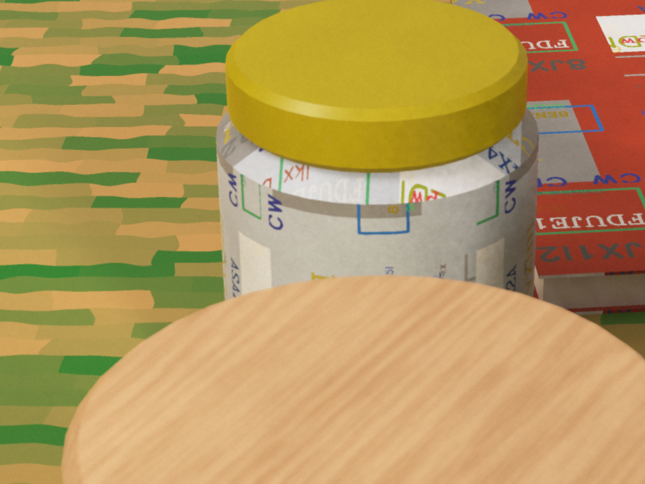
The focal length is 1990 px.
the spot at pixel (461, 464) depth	23.3 centimetres
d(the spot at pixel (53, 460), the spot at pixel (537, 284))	14.4 centimetres
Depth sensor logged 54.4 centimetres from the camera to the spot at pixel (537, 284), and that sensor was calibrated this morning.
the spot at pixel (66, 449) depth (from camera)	24 centimetres
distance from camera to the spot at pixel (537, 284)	54.4 centimetres
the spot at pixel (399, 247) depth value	42.7 centimetres
